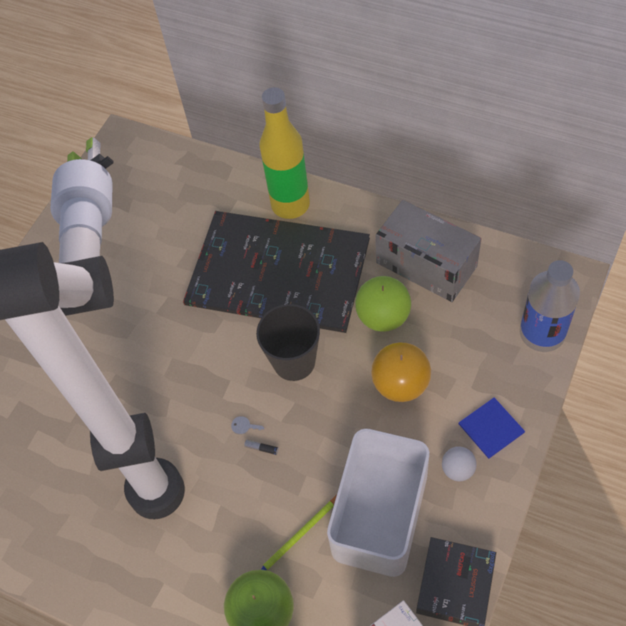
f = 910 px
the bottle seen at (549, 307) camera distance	44.5 in.
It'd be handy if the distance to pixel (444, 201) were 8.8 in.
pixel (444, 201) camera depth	65.4 in.
